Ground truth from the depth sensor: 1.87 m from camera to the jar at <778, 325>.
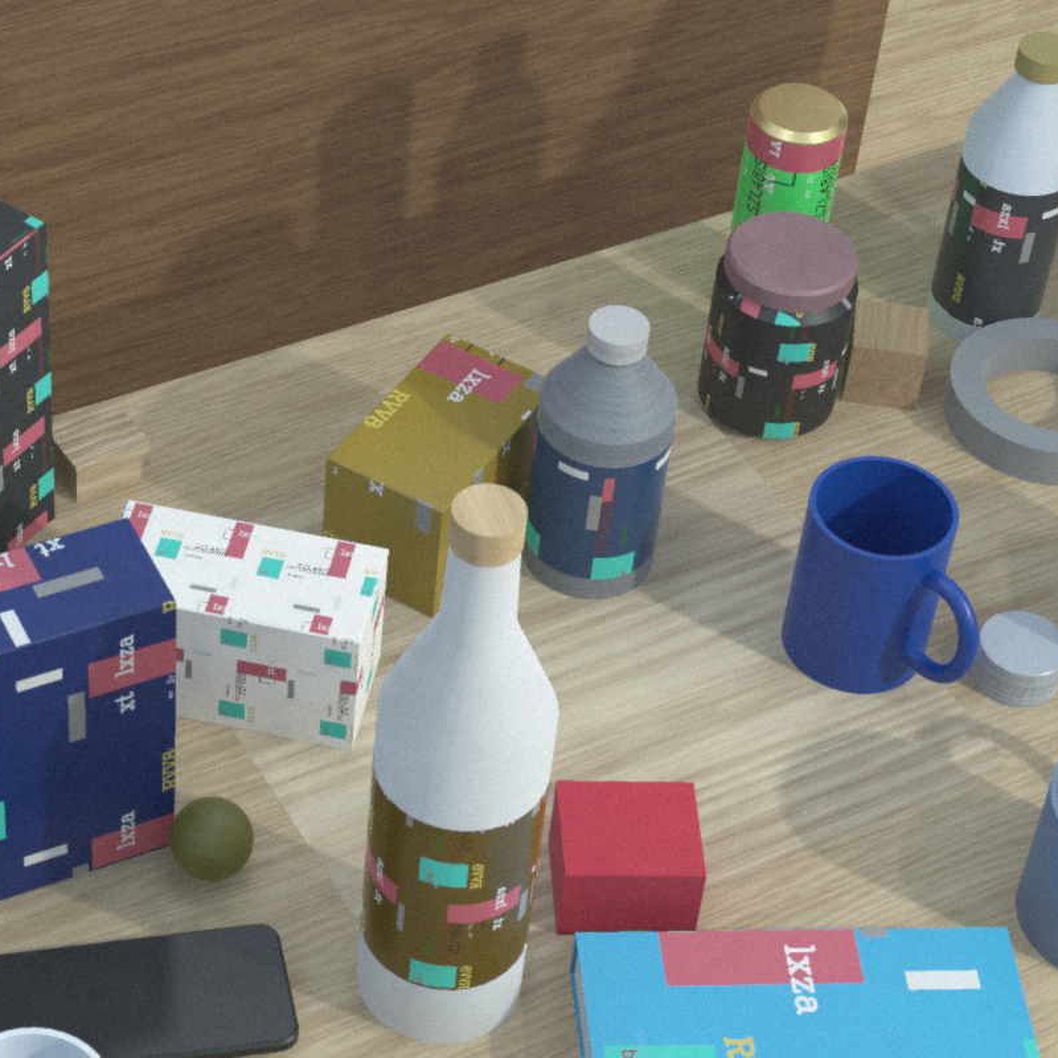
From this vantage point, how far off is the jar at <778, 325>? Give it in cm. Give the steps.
Depth = 187.0 cm (your figure)
So the depth is 187.0 cm.
